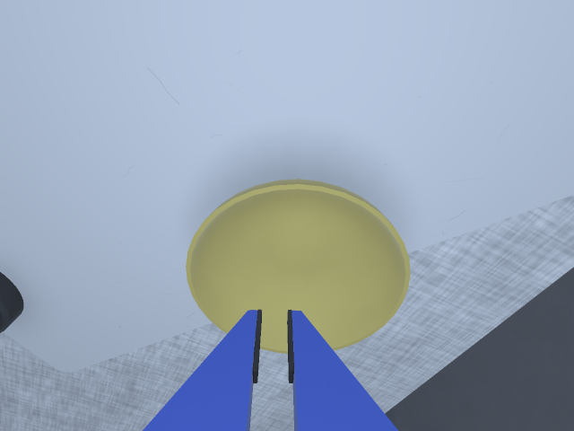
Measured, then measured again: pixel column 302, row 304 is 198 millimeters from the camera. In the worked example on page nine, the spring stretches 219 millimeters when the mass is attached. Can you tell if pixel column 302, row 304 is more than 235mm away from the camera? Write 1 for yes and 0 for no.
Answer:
0
